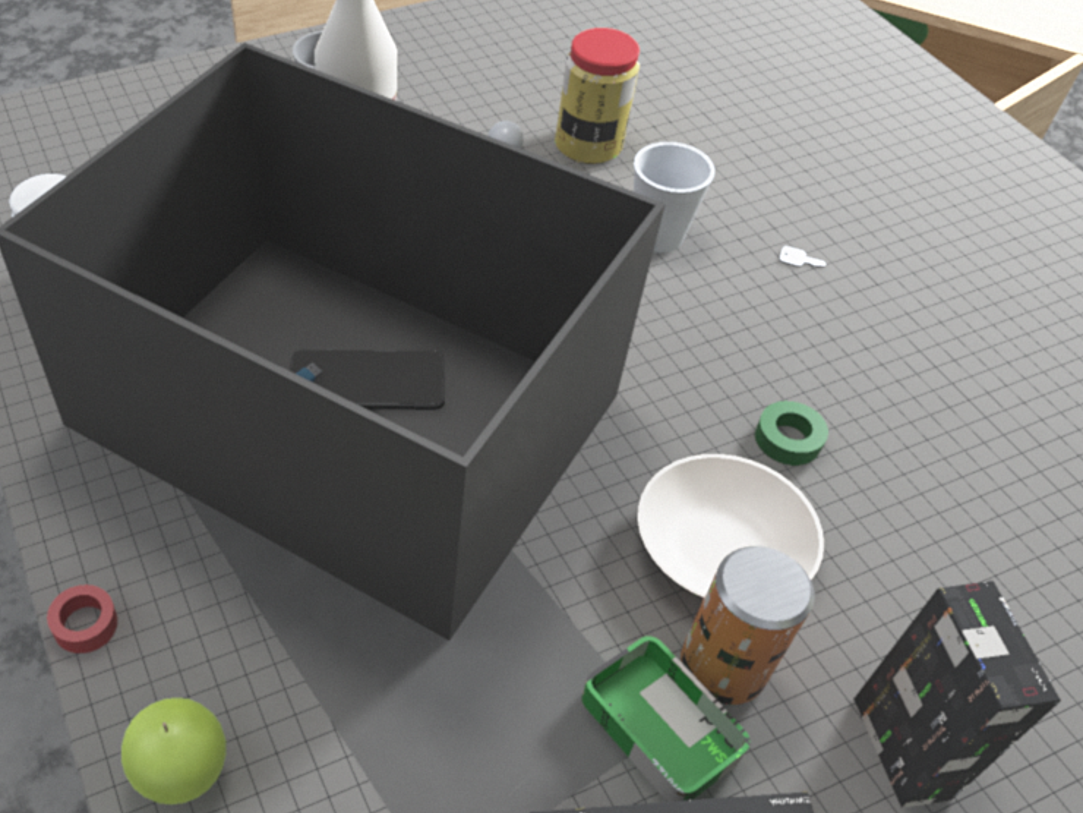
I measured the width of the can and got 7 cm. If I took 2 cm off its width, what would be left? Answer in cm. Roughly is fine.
5 cm

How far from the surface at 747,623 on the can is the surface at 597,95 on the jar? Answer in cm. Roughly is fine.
73 cm

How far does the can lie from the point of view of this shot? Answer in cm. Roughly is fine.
82 cm

